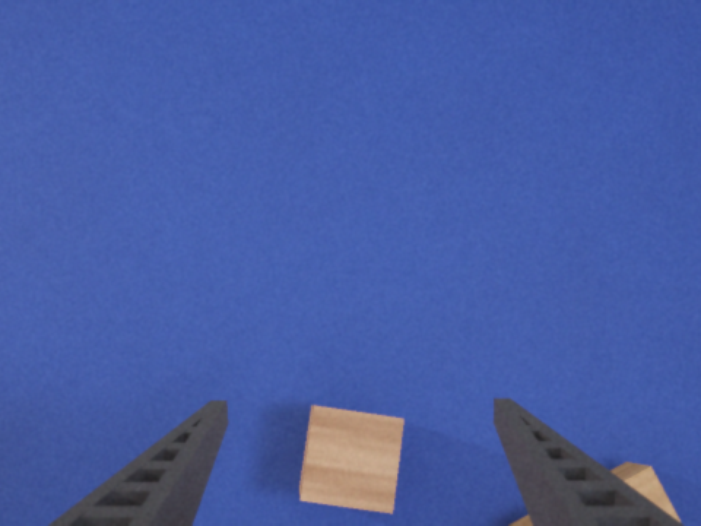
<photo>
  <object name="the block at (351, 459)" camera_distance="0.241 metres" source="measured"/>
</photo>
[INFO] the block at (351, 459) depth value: 0.241 metres.
